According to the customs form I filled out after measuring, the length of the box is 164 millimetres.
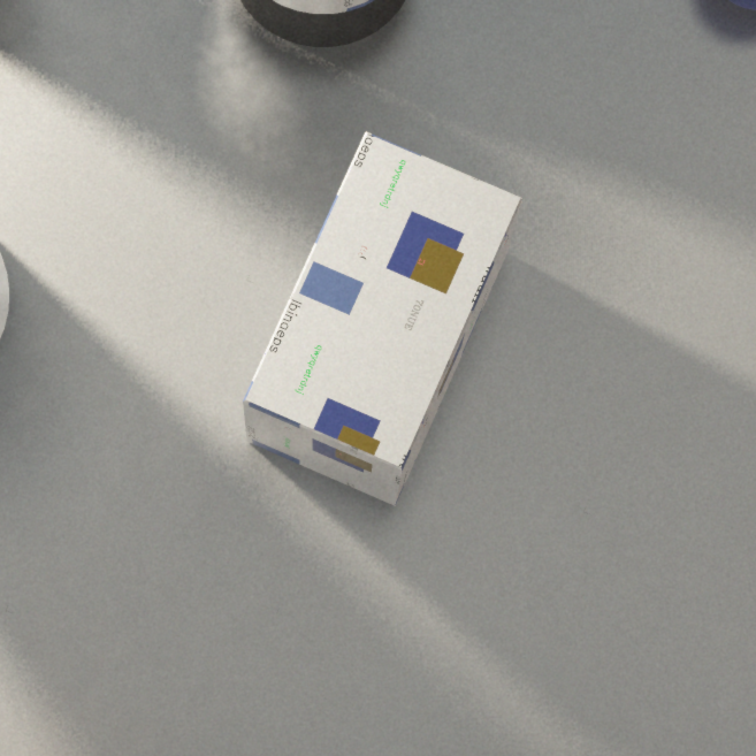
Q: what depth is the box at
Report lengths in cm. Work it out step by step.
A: Physical size = 16.4 cm (from the question)
Edge pixels: (312, 469), (446, 166)
Apparent size = sqrt((446 - 312)^2 + (469 - 166)^2) = 331 px
Focal length ≈ 2810 px
Depth = focal length * physical size / apparent size = 2810 * 16.4 / 331 = 139.2 cm
